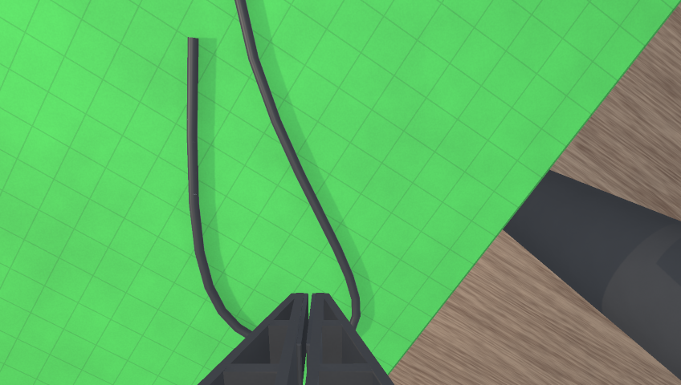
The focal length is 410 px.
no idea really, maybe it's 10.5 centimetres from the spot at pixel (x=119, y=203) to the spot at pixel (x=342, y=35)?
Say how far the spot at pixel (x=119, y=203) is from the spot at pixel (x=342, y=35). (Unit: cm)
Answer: 13.1
